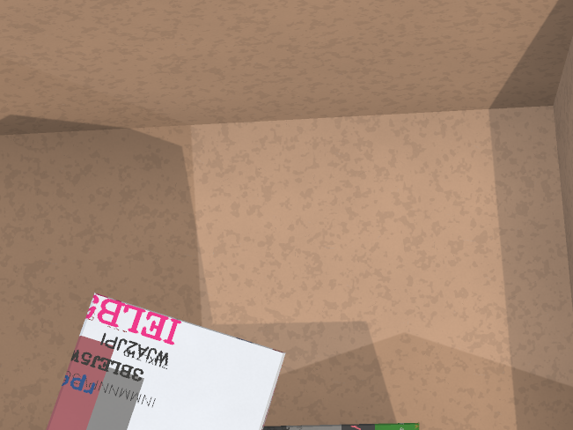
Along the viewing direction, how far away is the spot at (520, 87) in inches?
46.1
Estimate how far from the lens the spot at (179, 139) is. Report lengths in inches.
46.7
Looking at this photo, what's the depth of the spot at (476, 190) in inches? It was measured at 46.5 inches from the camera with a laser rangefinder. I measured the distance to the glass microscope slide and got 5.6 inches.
46.5
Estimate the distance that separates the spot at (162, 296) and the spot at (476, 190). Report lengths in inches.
5.1
